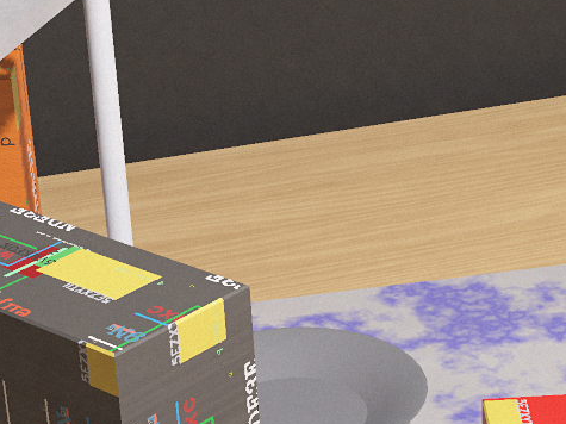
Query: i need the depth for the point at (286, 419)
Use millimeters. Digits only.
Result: 1057
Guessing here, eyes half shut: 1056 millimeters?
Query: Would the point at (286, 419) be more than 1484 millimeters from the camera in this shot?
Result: No.
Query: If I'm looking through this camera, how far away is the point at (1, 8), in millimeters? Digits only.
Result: 938
